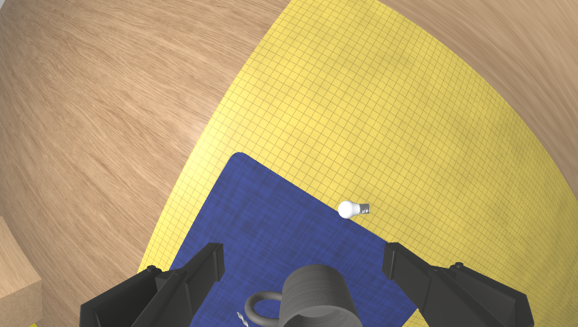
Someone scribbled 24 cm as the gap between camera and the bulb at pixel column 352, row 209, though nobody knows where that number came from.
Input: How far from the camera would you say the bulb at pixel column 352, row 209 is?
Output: 24.8 cm
